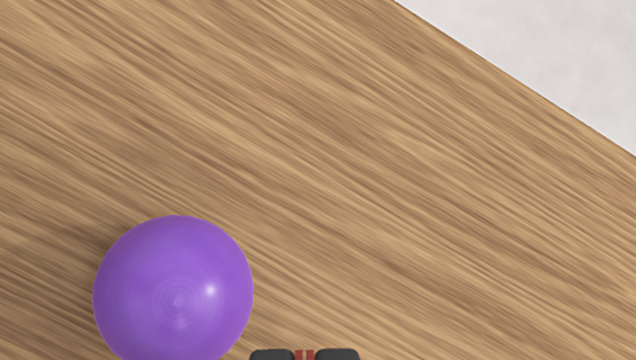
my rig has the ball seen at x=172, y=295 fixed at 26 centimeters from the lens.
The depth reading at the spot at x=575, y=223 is 37.4 centimeters.
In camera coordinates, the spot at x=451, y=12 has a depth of 143.4 centimeters.
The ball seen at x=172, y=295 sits 26 centimeters from the camera.
